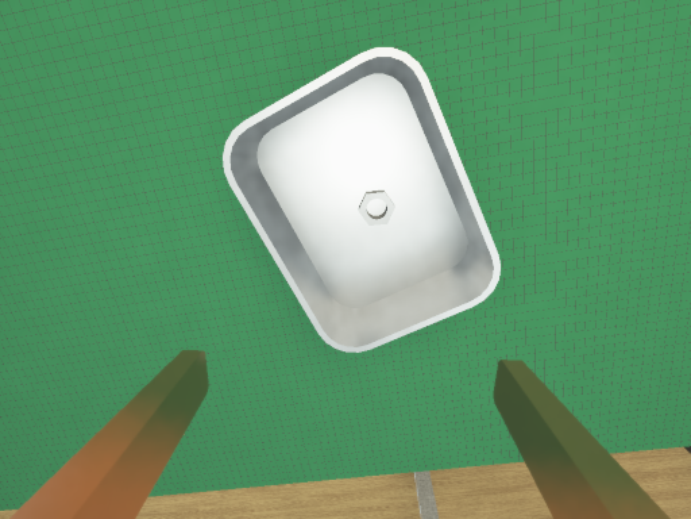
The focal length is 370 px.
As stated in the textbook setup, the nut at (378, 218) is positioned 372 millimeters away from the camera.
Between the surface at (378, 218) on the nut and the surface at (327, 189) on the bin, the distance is 60 millimeters.
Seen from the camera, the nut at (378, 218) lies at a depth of 372 millimeters.
